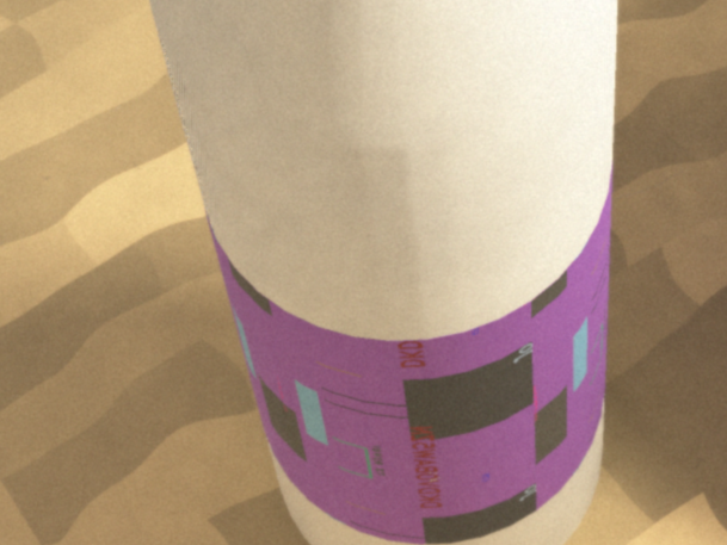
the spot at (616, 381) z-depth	66 centimetres
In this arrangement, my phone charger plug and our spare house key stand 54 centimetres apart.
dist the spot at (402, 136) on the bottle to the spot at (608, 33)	5 centimetres
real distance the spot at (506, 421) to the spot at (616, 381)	12 centimetres
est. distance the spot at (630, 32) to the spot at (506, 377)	21 centimetres
